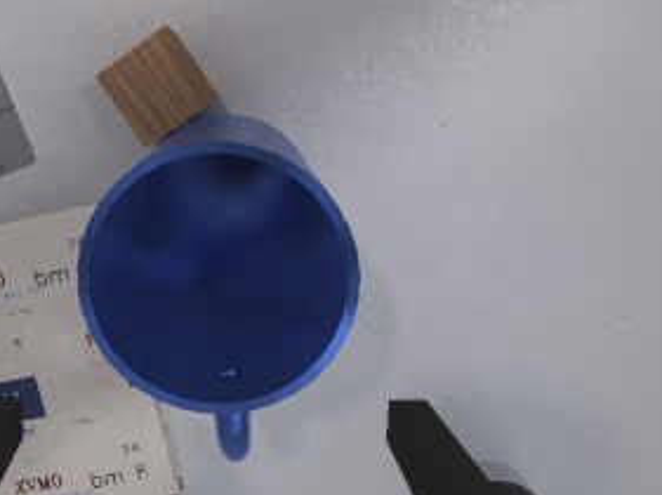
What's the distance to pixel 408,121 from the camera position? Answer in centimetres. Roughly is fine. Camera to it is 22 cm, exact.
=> It's 22 cm, as stated.
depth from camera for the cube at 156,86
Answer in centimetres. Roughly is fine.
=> Depth: 18 cm.
